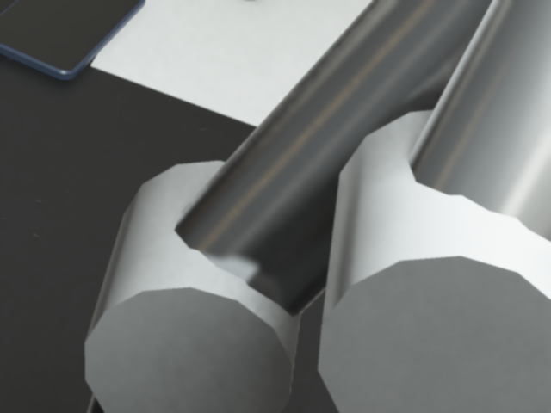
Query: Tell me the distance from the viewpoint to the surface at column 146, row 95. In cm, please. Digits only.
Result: 120
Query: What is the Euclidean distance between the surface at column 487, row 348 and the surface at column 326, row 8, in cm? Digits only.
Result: 84.5
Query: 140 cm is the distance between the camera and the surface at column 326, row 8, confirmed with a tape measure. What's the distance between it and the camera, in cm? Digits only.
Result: 140
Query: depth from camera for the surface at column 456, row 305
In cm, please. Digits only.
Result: 56.1
